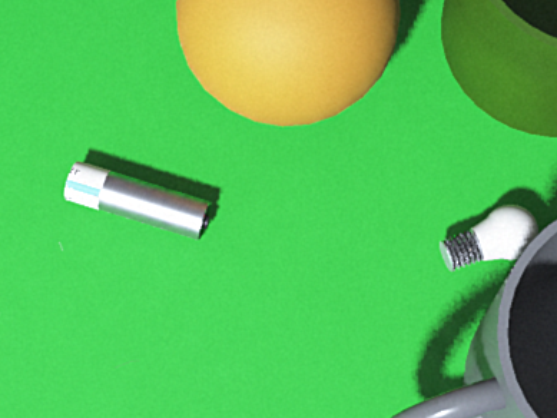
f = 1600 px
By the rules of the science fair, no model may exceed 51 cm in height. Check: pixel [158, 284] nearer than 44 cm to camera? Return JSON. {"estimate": false}
